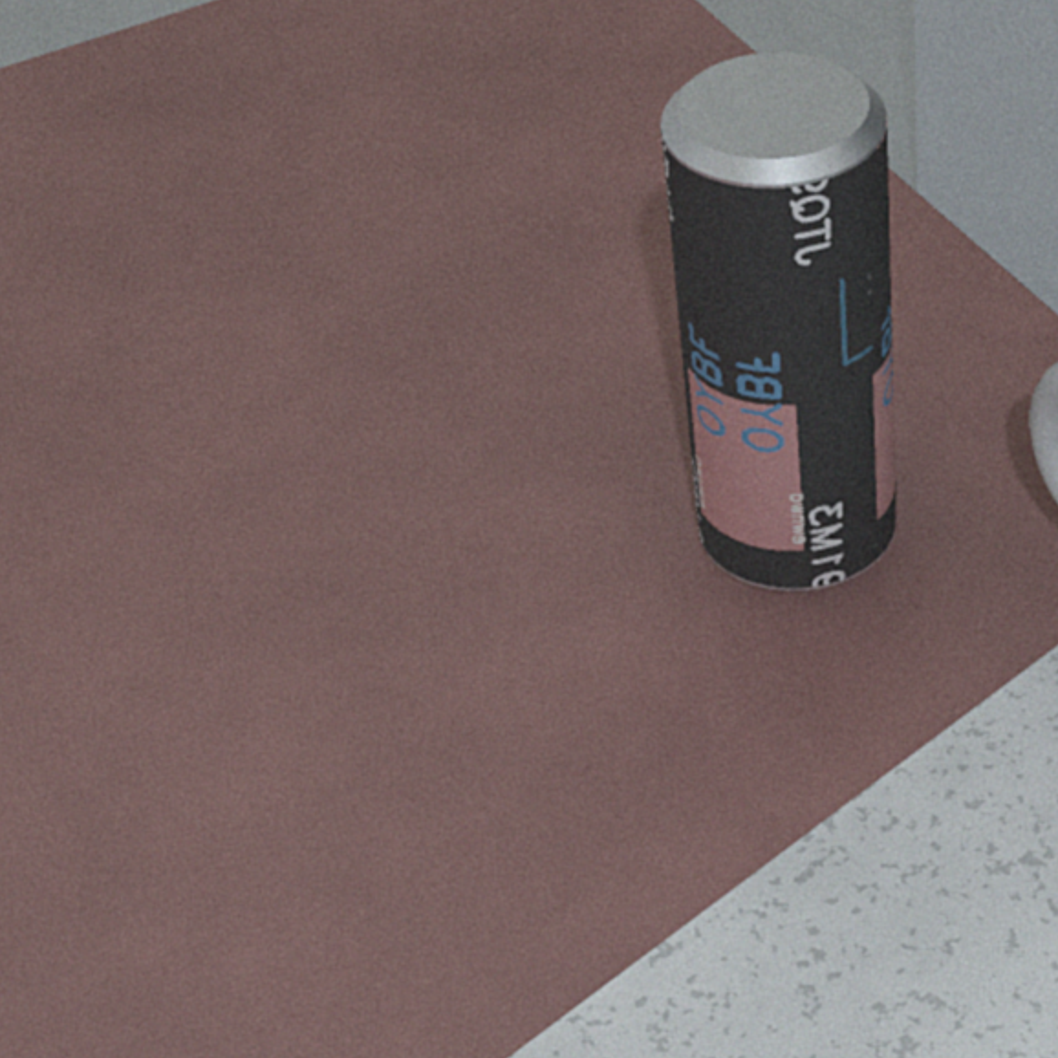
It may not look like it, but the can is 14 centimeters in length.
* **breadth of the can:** 5 centimeters
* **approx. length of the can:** 14 centimeters
